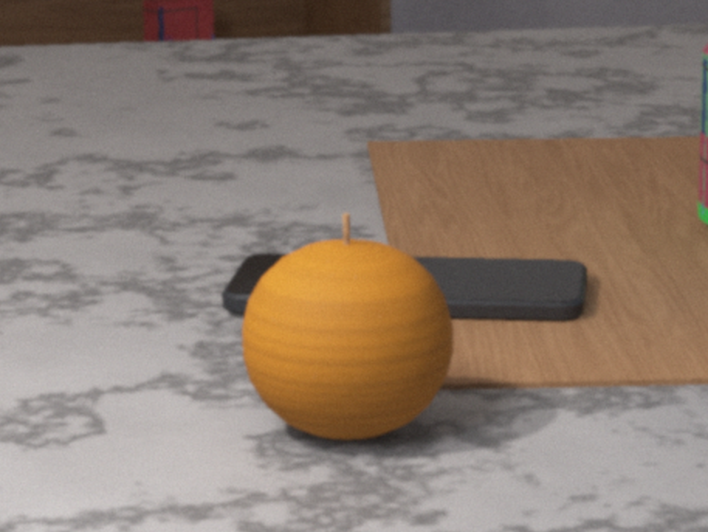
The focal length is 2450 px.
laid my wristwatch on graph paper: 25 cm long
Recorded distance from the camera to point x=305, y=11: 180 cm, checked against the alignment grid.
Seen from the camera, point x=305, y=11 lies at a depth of 180 cm.
